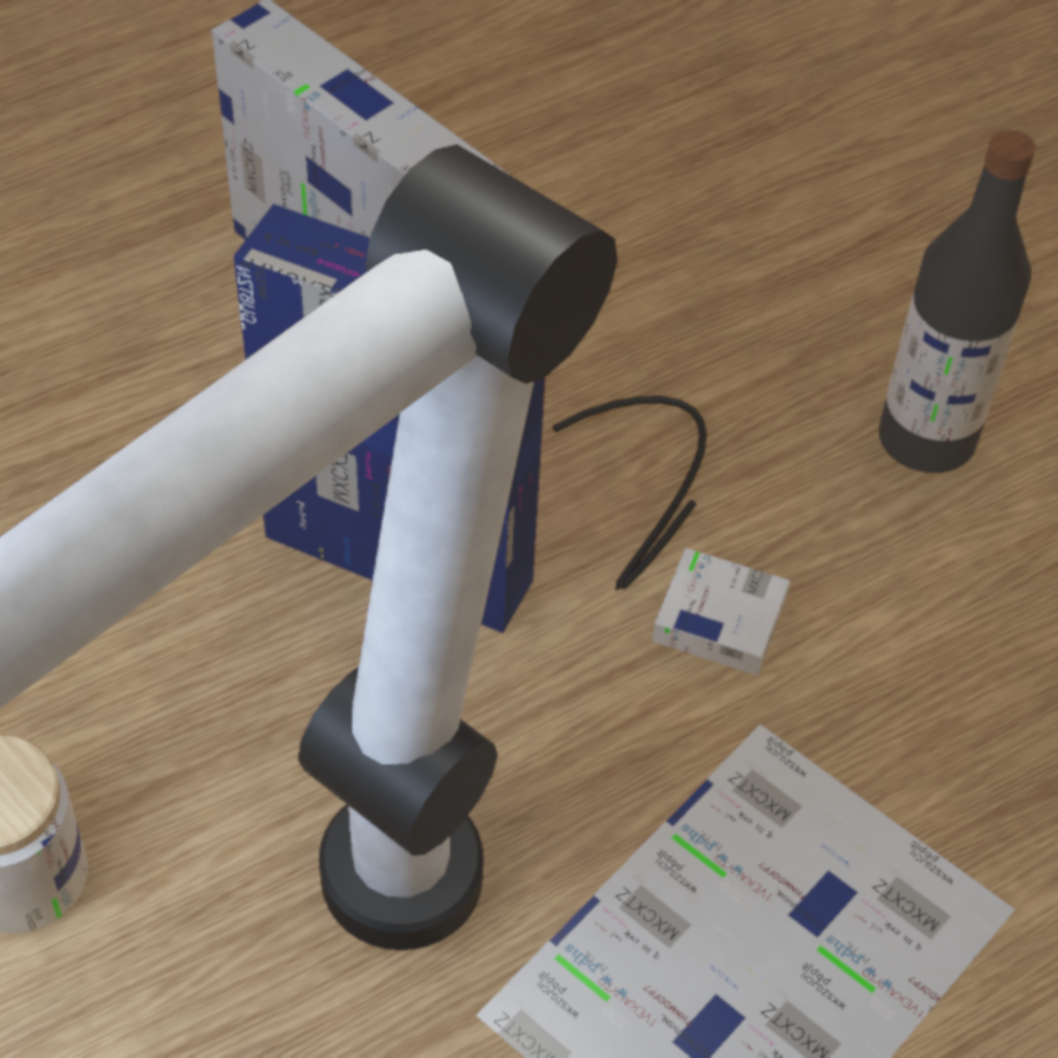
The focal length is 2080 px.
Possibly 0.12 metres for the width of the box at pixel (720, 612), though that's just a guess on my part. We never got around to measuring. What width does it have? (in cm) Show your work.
Depth ≈ 148.9 cm
Edges: (668, 593), (774, 628)
Span in the image = sqrt((774 - 668)^2 + (628 - 593)^2) = 112 px
Real span = depth * span in the image / focal length = 148.9 * 112 / 2080 = 8.0 cm
